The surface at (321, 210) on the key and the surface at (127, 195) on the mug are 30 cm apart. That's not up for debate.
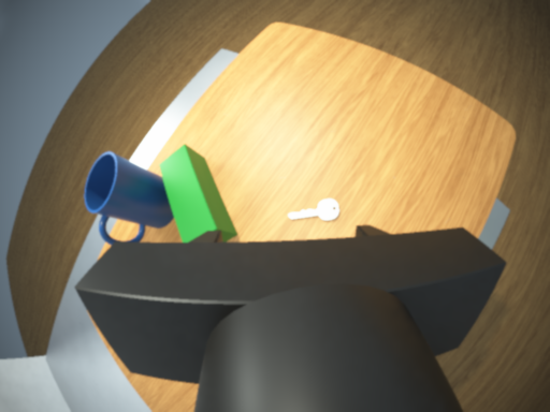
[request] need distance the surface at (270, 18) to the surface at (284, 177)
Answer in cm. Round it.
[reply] About 260 cm.
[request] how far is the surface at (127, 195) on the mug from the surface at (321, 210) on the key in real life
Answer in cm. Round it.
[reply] 30 cm.
